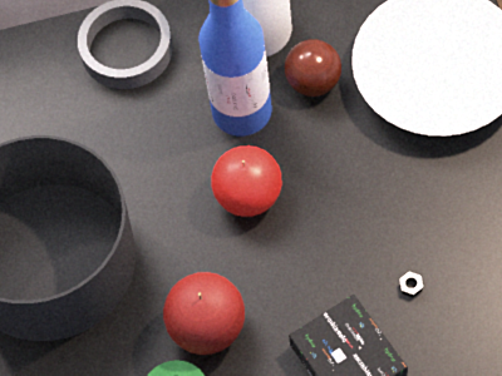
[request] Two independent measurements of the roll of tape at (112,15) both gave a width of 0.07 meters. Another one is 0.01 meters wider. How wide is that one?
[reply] 0.08 meters
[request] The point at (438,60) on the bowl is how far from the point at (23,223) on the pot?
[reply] 0.34 meters
